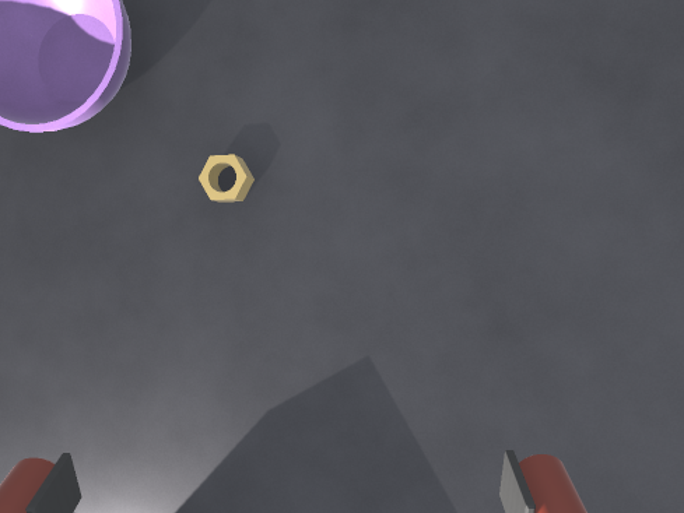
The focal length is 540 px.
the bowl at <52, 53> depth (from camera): 255 mm
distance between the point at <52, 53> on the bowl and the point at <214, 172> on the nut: 101 mm
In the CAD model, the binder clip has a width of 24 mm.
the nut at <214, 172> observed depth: 239 mm
